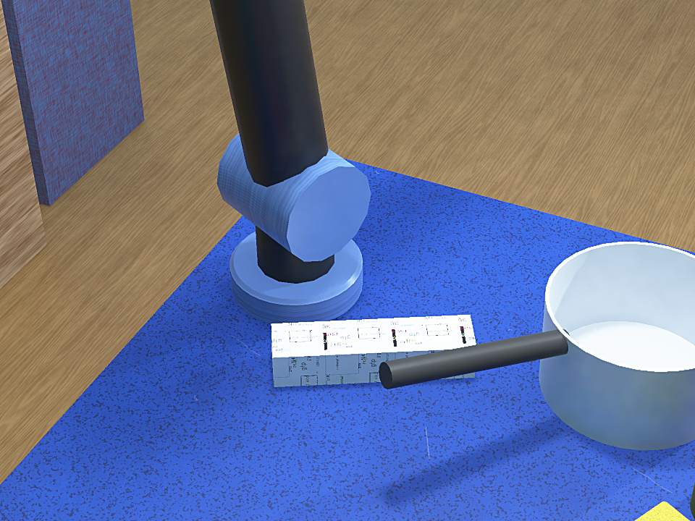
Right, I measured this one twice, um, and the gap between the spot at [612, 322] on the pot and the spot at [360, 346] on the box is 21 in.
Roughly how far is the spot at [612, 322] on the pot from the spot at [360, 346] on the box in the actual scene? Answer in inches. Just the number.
21
